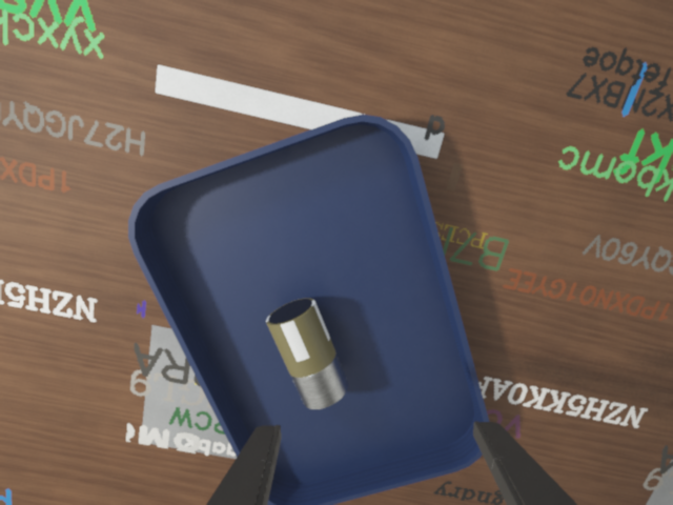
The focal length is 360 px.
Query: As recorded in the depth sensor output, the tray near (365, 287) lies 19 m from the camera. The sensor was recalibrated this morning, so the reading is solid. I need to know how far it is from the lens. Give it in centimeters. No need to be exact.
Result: I think there's been a mix-up: it looks like 19 centimetres, not 19 m.
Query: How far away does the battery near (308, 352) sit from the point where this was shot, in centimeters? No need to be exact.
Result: ~17 centimetres.
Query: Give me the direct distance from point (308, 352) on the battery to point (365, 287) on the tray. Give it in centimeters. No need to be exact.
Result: ~4 centimetres.
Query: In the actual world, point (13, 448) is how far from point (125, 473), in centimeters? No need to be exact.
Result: ~7 centimetres.
